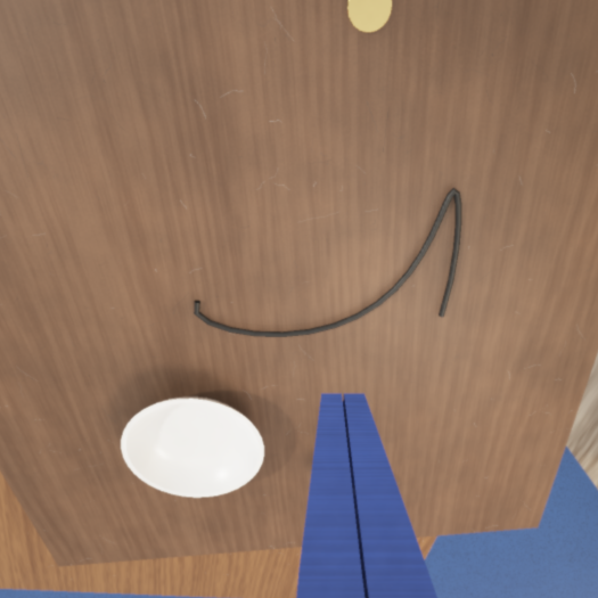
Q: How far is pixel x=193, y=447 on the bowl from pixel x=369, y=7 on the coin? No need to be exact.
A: approximately 28 cm
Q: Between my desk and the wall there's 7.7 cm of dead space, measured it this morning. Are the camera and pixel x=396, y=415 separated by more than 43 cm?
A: no
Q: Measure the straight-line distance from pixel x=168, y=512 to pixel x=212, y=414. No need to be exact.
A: approximately 12 cm
